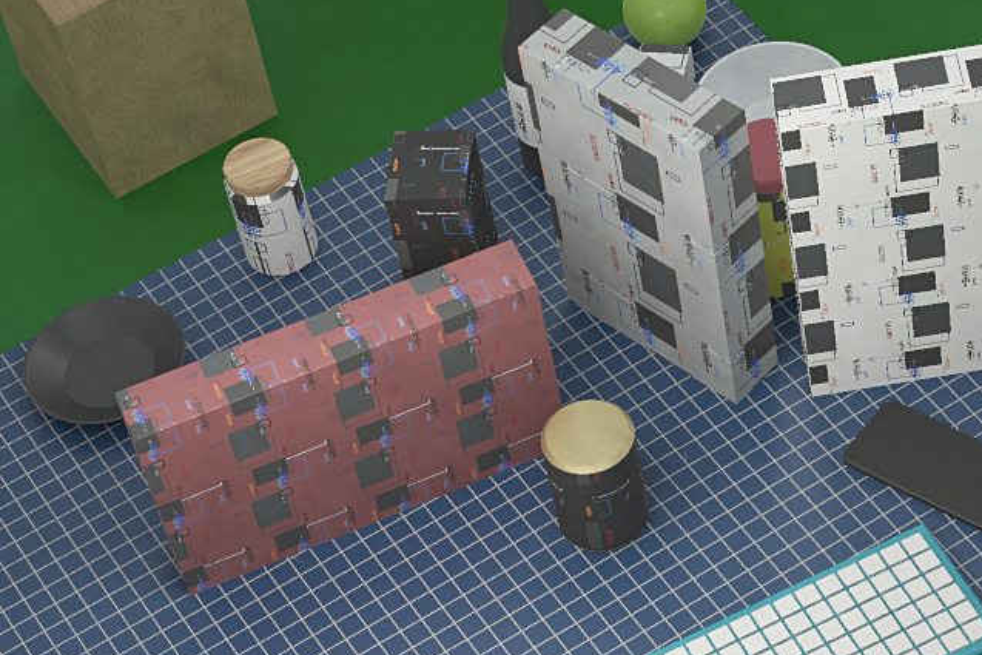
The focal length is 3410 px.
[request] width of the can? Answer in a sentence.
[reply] The width across the can works out to 0.07 meters.
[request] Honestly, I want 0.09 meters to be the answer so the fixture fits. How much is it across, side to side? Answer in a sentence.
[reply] The can has a width of 0.07 meters.
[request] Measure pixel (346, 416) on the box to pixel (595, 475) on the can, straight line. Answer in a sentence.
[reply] Going straight from pixel (346, 416) on the box to pixel (595, 475) on the can covers 0.2 meters.
